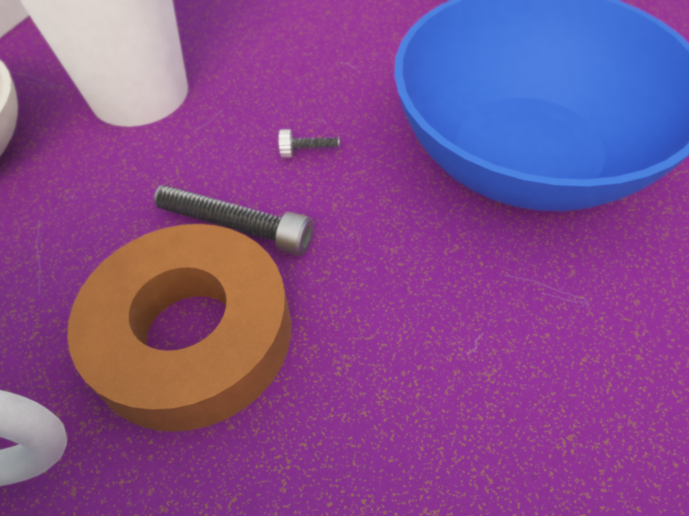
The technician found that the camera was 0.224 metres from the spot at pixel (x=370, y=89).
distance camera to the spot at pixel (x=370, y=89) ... 0.224 metres
